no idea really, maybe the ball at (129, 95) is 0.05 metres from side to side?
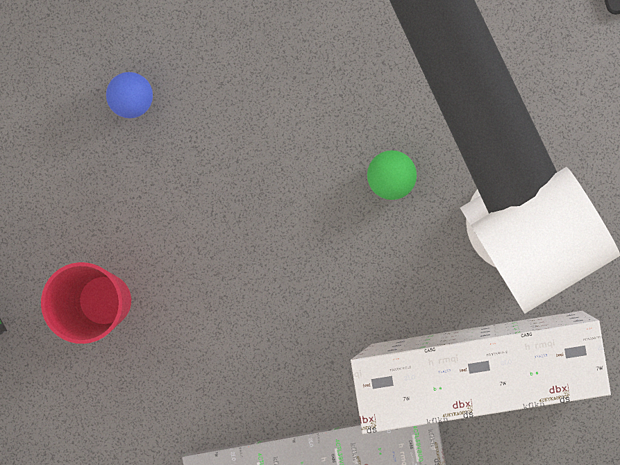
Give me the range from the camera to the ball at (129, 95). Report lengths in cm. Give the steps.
Physical size ≈ 3.9 cm
Opposite edges: (106, 95), (152, 95)
Size in pixels = 152 − 106 = 46 px
Focal length ≈ 2030 px
Depth = focal length × physical size ÷ size in pixels = 2030 × 3.9 ÷ 46 = 172.1 cm
